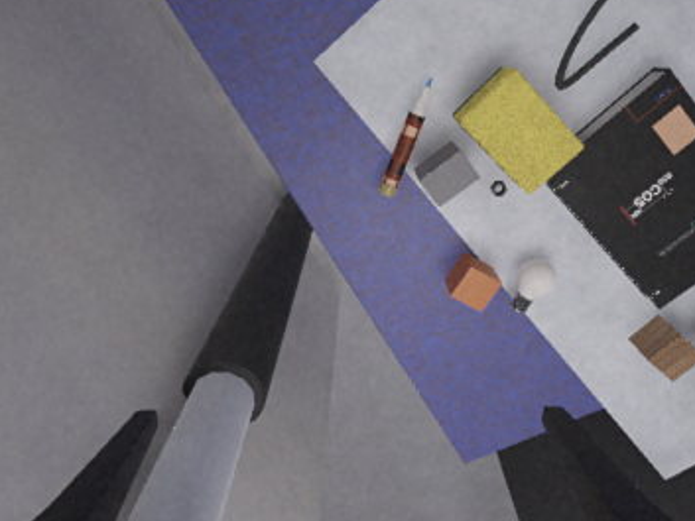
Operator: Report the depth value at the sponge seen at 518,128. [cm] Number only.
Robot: 37.2
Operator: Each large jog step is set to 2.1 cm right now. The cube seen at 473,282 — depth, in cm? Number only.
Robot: 43.7
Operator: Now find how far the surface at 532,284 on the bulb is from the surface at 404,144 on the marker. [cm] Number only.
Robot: 17.8
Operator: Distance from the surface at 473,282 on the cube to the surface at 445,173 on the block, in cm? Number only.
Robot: 11.1
